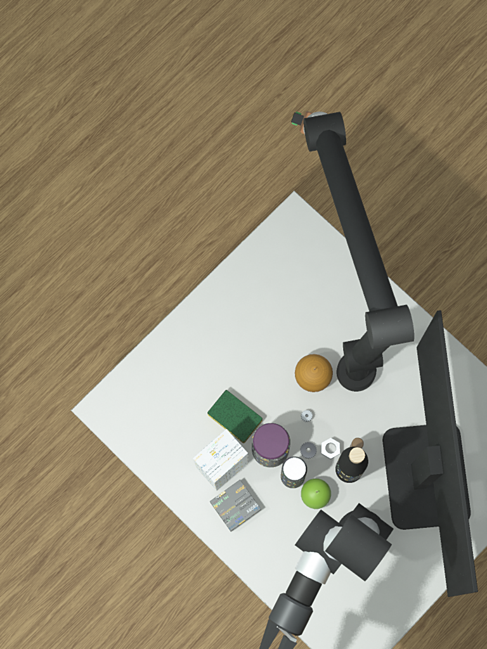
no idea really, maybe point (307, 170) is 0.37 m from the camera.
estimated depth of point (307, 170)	3.59 m
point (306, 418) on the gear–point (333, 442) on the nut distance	0.08 m
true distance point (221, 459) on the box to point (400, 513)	0.42 m
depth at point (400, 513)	2.75 m
